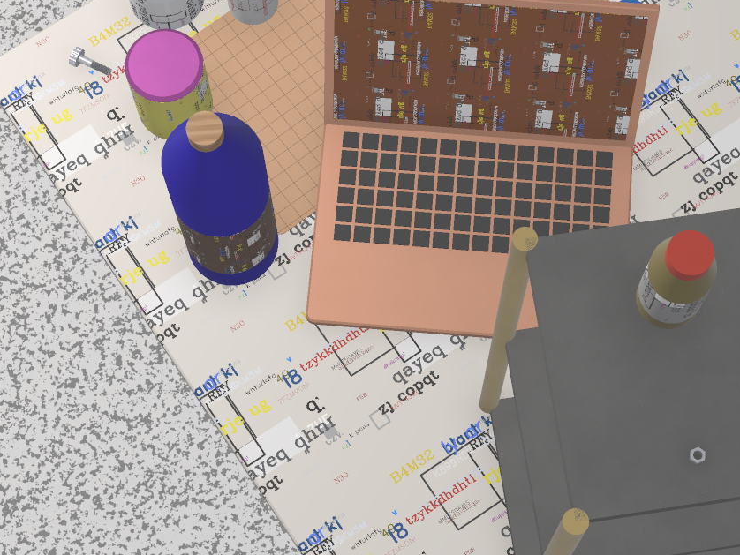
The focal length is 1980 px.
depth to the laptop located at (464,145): 6.3 feet
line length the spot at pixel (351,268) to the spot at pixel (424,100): 0.6 feet
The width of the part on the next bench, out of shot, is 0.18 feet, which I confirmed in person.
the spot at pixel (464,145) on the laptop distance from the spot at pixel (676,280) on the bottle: 2.2 feet
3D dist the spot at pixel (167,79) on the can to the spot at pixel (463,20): 0.9 feet
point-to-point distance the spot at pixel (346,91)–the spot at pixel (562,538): 2.2 feet
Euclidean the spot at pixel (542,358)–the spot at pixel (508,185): 1.1 feet
